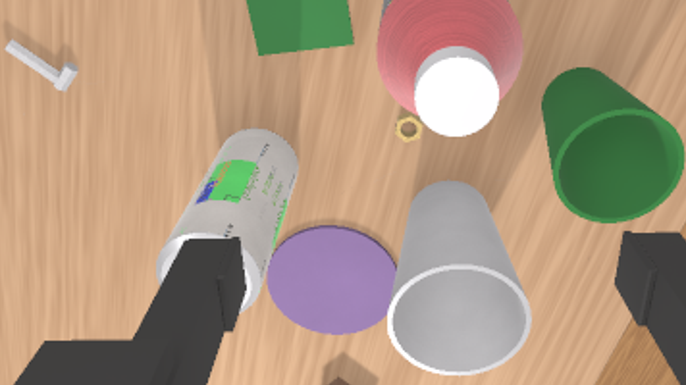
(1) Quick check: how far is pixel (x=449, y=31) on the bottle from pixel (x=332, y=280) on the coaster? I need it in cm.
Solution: 27.4 centimeters
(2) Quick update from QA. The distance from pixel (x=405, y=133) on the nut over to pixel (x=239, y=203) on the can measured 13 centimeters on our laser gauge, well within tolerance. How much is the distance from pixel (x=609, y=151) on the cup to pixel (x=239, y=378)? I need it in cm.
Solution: 35.3 centimeters
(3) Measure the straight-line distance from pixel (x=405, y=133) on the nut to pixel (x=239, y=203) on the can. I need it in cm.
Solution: 13 centimeters
